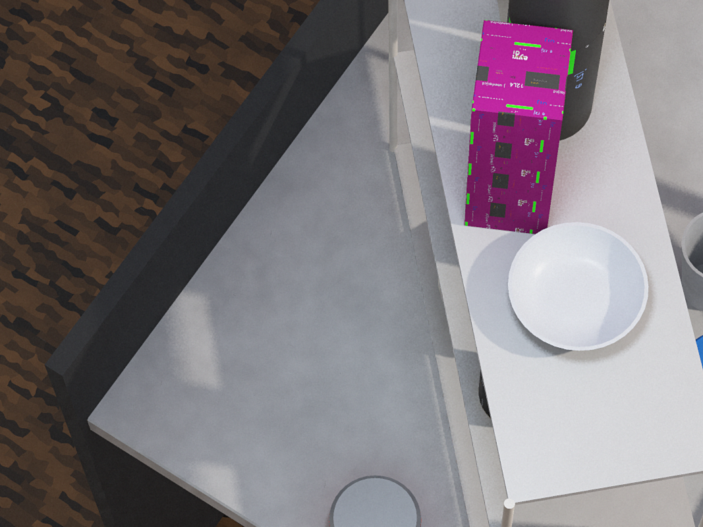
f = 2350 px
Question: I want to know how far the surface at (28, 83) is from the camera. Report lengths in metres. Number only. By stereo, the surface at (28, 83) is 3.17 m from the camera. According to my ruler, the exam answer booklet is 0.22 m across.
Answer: 3.17

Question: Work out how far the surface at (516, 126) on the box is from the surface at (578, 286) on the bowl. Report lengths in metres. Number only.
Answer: 0.19

